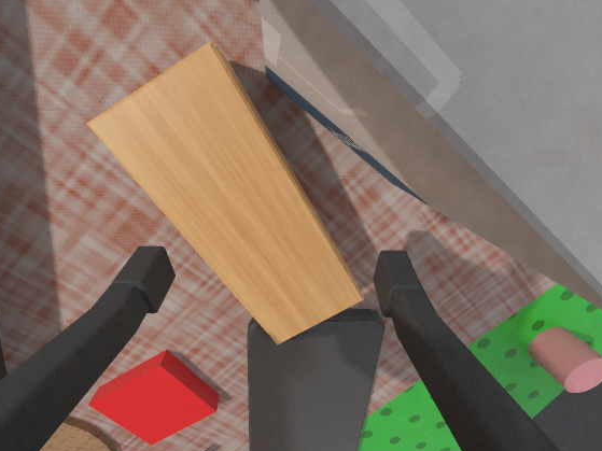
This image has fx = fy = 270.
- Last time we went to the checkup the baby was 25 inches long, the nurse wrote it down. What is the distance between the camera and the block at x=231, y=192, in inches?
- roughly 3.4 inches
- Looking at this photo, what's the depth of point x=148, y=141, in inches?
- roughly 3.1 inches
